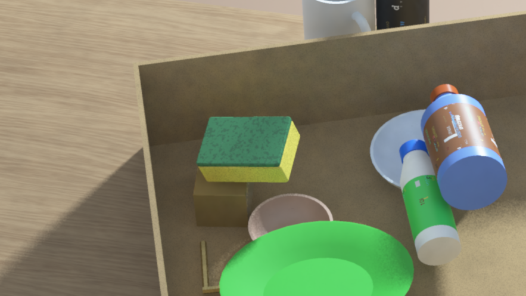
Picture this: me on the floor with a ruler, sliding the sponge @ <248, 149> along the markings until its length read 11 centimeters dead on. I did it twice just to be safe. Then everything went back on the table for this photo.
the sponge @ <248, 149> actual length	11 centimeters
